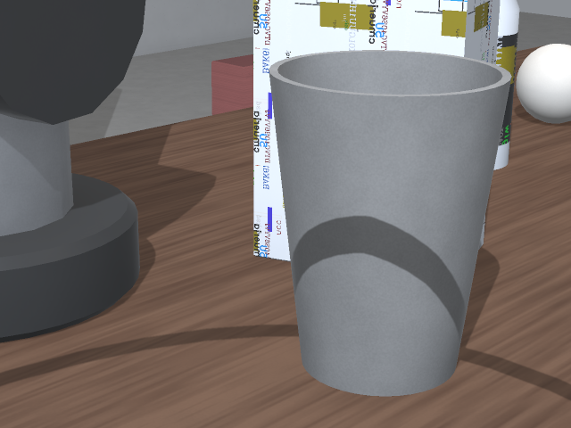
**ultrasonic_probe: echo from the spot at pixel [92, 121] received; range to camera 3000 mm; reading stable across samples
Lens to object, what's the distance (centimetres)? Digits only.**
300

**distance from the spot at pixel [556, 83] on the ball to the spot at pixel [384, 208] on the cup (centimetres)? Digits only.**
38.4

